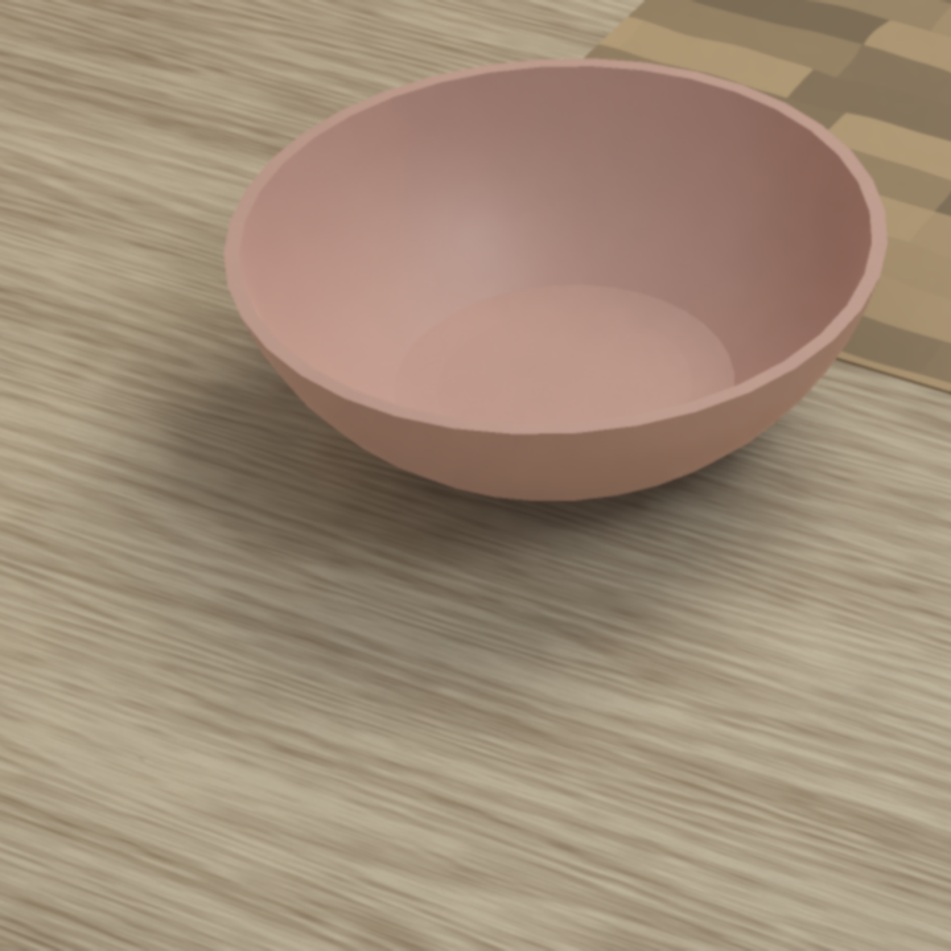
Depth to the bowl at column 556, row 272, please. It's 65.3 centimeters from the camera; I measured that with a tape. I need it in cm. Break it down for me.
Distance = 65.3 cm (given)
There's nothing to calculate: the depth is 65.3 cm.
